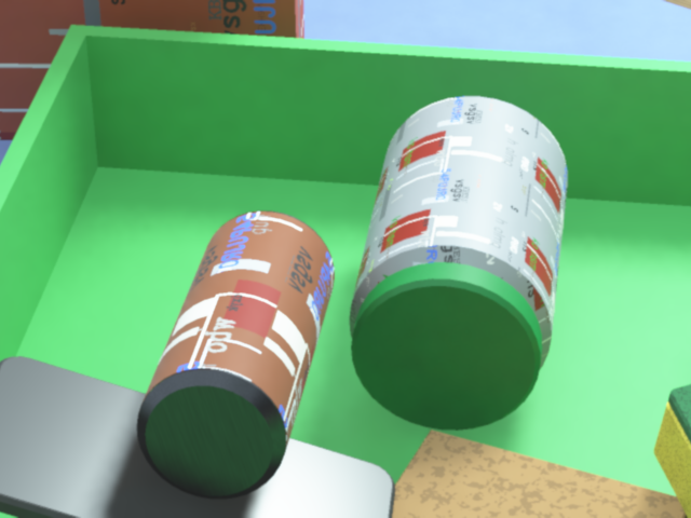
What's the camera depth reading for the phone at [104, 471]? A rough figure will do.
about 76 centimetres
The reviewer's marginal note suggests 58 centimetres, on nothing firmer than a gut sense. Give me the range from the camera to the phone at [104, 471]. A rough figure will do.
about 76 centimetres
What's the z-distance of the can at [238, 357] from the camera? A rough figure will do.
about 75 centimetres
